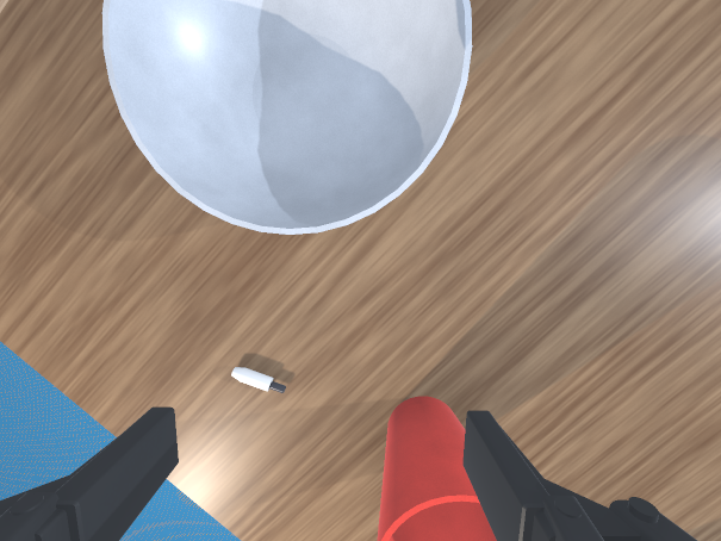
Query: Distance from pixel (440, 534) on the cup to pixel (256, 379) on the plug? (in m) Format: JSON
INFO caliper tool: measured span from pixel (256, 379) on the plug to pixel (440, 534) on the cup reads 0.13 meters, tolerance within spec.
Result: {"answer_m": 0.13}
